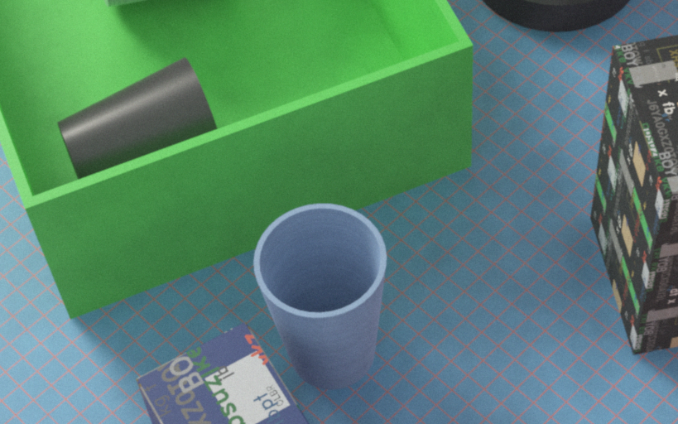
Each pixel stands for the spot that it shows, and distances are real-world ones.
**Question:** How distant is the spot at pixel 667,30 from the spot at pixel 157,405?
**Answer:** 43.2 cm.

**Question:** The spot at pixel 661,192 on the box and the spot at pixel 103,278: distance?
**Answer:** 33.3 cm.

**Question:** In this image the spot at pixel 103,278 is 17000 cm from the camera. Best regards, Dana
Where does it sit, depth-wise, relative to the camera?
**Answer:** It looks closer to 94 cm, so I'd double-check that 17000 cm.

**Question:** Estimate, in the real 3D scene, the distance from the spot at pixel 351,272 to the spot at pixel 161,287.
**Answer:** 12.8 cm.

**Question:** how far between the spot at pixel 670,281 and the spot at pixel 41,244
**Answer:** 34.1 cm.

